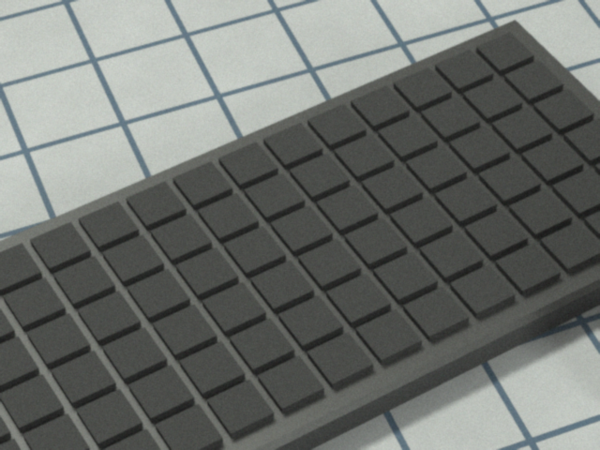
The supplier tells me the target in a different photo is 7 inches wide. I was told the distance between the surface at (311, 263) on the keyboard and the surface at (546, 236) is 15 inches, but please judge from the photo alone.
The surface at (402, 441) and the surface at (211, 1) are 9 inches apart.
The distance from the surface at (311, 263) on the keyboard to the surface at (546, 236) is 3 inches.
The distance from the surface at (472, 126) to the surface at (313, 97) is 3 inches.
